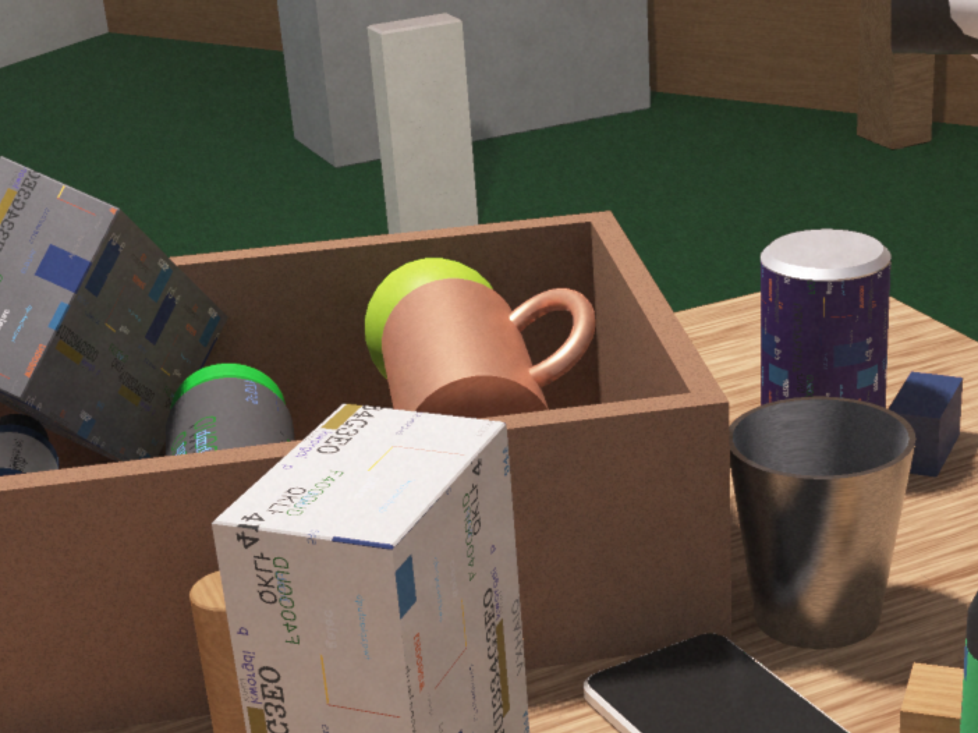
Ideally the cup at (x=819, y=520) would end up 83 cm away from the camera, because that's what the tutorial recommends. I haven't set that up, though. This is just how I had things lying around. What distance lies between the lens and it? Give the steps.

Real span ≈ 6.9 cm
Opposite edges: (740, 523), (899, 523)
Span in pixels = 899 - 740 = 159 px
Focal length ≈ 1820 px
Distance = focal length * real span / span in pixels = 1820 * 6.9 / 159 = 79.0 cm
